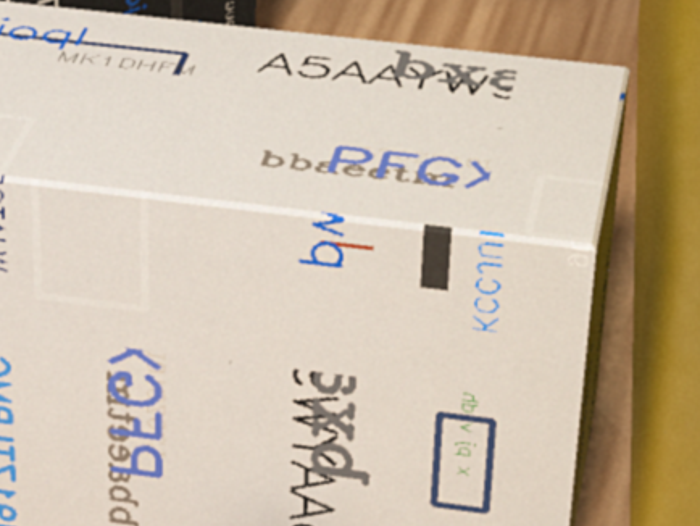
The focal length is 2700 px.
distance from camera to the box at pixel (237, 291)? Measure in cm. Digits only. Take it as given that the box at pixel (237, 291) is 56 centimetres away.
56
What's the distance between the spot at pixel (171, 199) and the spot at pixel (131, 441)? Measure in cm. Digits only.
6.3
